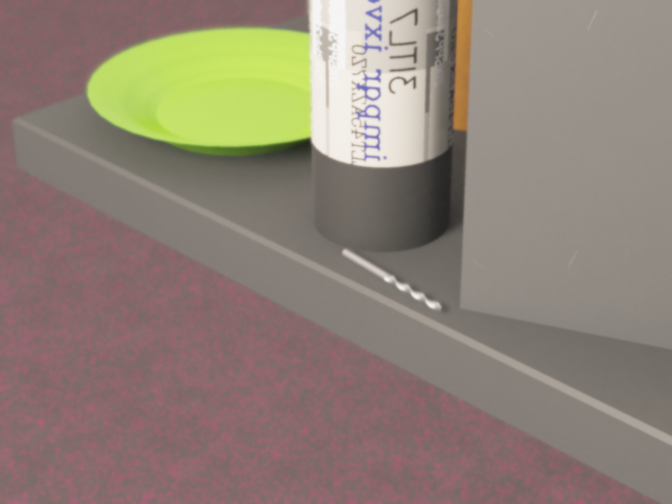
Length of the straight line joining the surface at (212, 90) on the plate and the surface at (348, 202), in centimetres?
About 17.4 centimeters, straight-line.
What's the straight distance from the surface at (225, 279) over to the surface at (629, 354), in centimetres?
They're about 194.6 centimeters apart.
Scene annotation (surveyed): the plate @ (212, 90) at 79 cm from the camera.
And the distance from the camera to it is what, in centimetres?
The depth is 79 centimeters.
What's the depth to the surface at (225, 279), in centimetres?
The depth is 250.9 centimeters.
